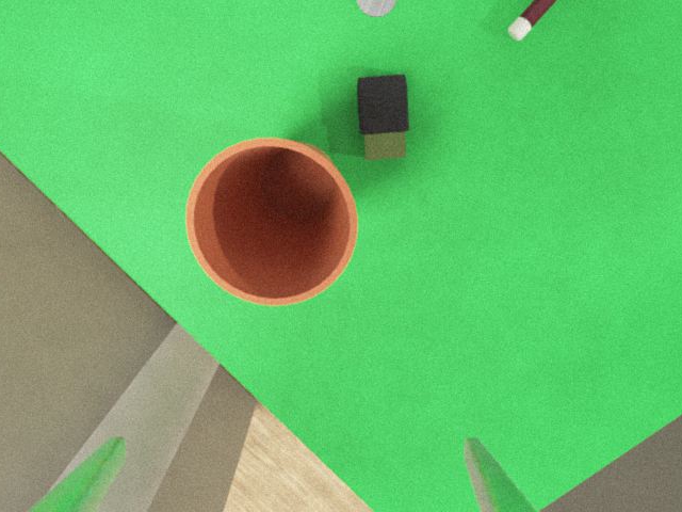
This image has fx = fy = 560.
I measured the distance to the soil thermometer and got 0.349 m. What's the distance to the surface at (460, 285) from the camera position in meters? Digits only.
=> 0.337
